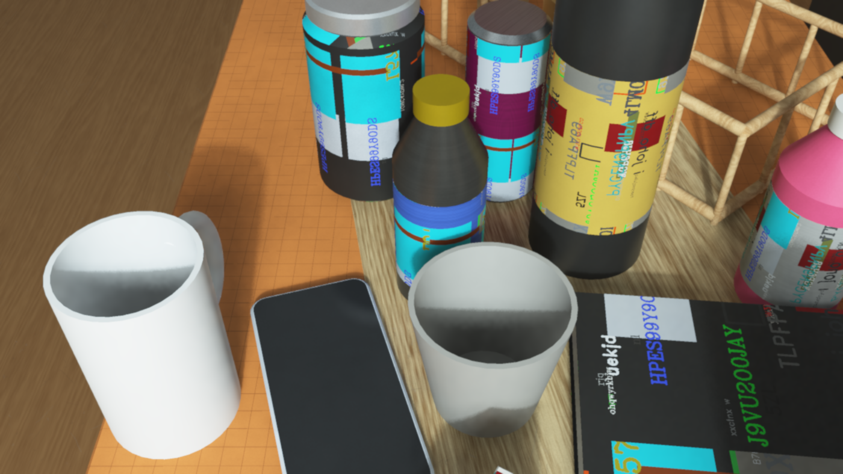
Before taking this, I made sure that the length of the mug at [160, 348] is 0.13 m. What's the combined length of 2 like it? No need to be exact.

0.26 m

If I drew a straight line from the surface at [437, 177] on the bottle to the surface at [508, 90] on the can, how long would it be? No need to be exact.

0.1 m

